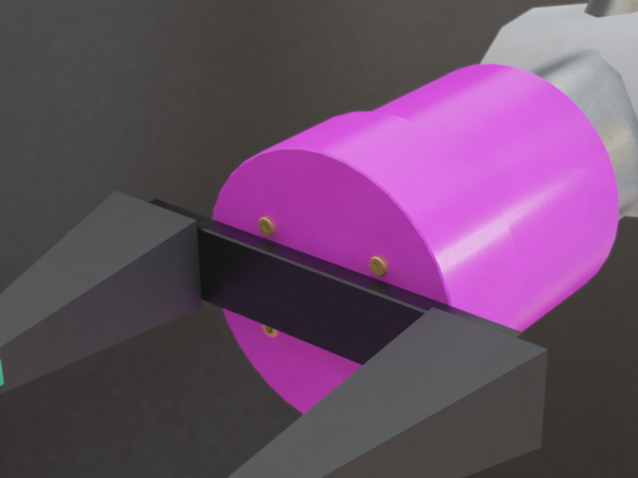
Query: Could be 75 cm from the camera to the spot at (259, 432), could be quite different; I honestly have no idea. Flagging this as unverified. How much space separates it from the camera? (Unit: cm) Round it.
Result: 64 cm
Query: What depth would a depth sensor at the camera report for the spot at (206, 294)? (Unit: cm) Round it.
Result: 36 cm
